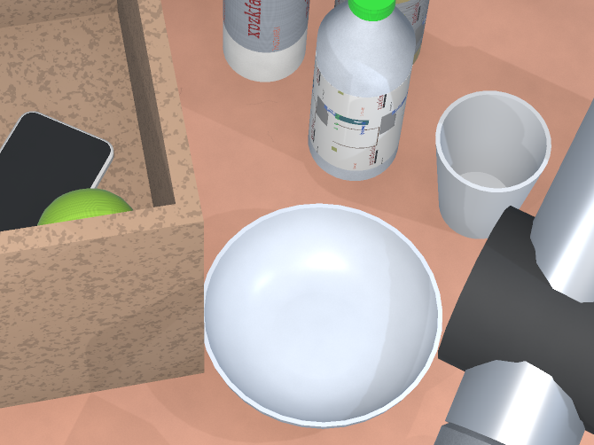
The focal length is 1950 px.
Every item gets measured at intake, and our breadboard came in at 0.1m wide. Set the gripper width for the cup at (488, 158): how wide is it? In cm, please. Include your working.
Depth: about 127.7 cm
Opposite edges: (436, 132), (529, 190)
Size in pixels = sqrt((529 - 436)^2 + (190 - 132)^2) = 110 px
Real size = depth * size in pixels / focal length = 127.7 * 110 / 1950 = 7.2 cm
